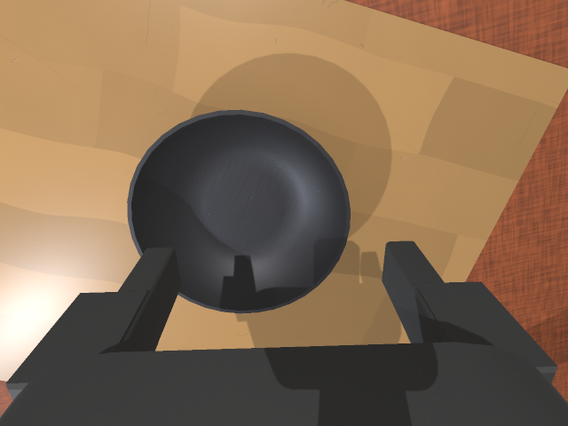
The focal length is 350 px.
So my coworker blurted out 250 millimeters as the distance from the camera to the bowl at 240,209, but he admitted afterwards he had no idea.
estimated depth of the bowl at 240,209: 294 millimeters
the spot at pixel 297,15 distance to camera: 244 millimeters
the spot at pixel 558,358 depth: 378 millimeters
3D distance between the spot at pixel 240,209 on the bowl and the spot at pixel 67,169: 140 millimeters
